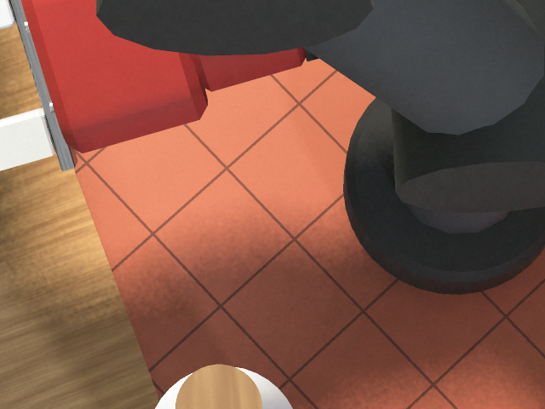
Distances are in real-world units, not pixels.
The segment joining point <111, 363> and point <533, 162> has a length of 266 millimetres.
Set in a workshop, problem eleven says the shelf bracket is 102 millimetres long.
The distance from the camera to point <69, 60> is 806 millimetres.
